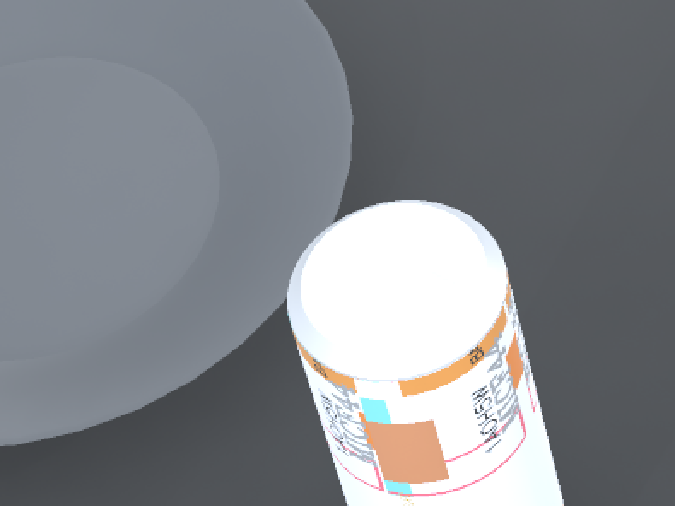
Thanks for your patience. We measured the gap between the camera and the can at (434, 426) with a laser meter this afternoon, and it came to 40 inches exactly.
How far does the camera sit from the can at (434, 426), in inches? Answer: 40 inches
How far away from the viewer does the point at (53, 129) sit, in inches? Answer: 48.7 inches
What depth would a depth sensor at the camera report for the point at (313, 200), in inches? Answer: 46.6 inches
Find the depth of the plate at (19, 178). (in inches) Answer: 48.3 inches
